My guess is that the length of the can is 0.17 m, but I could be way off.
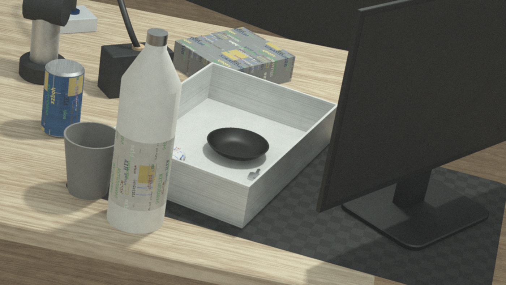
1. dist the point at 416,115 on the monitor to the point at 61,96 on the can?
0.59 m
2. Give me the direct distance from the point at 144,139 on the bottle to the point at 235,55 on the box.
0.63 m
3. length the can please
0.13 m
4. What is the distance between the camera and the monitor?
1.78 m
